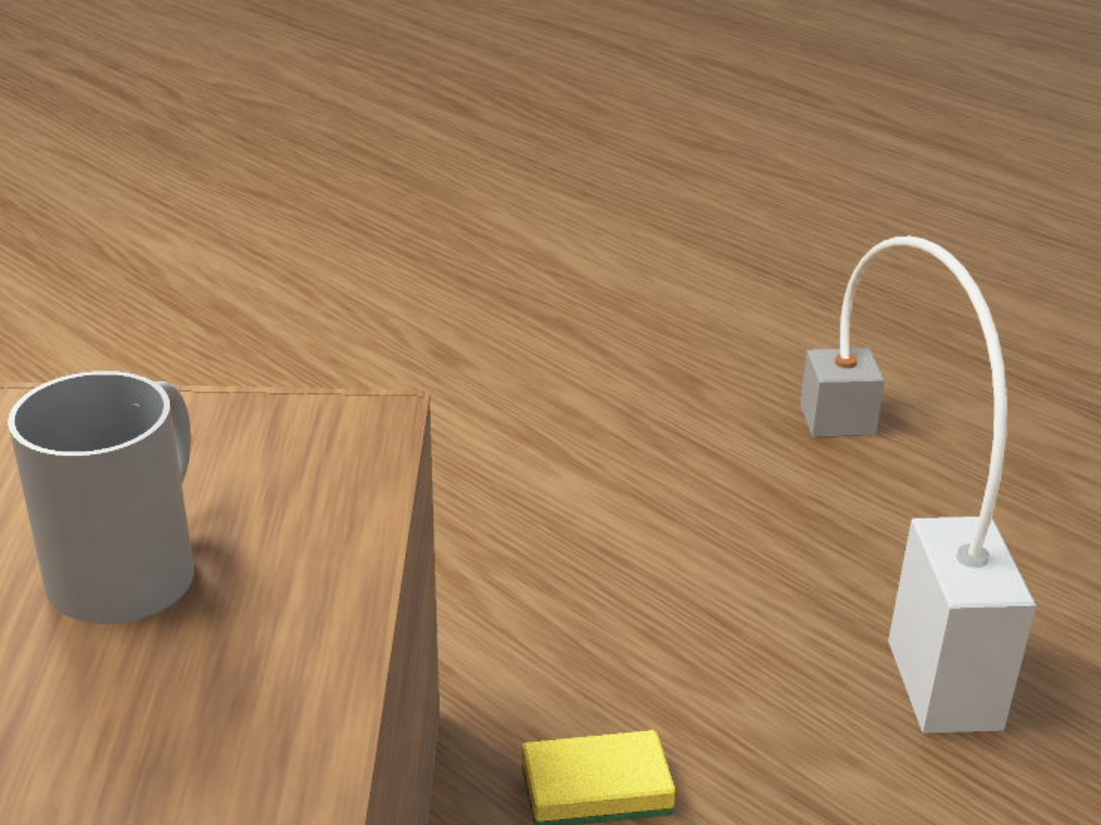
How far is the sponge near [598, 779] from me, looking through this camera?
Around 109.4 centimetres

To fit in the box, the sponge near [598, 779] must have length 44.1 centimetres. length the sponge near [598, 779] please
Around 9.7 centimetres

